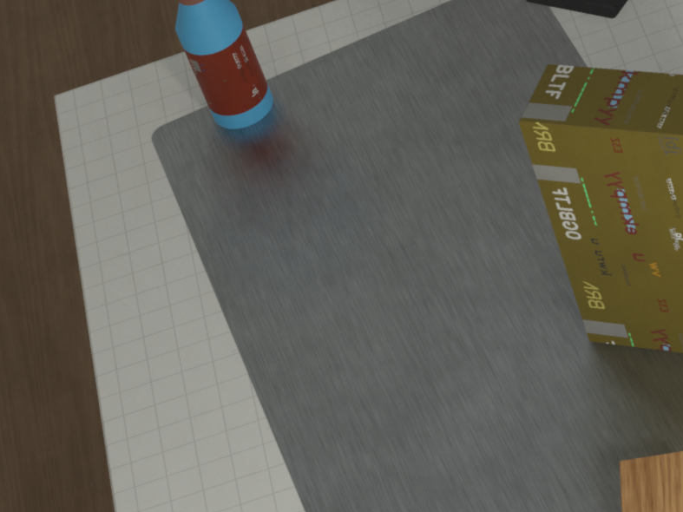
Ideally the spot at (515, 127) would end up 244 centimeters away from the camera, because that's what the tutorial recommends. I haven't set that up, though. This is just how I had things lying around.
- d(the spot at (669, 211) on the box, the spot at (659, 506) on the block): 20 centimeters
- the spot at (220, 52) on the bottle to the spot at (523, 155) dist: 26 centimeters
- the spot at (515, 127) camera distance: 208 centimeters
